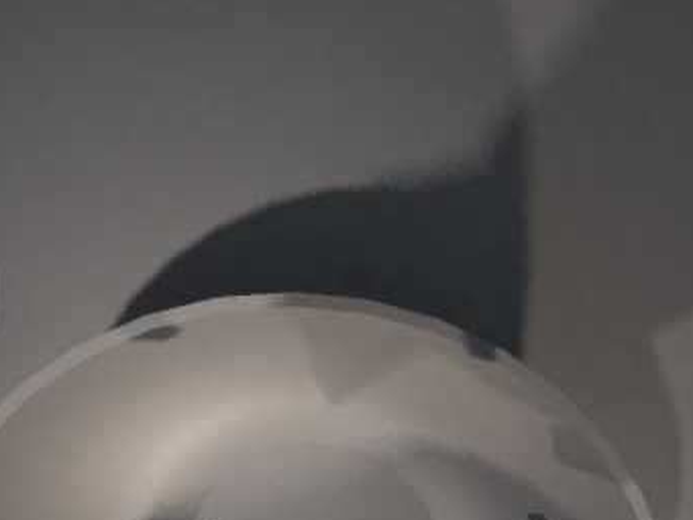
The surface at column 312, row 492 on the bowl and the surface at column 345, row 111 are 108 mm apart.
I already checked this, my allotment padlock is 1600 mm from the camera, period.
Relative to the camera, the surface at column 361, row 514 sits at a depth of 198 mm.
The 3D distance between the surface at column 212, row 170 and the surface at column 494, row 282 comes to 83 mm.
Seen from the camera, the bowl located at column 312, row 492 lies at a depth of 198 mm.
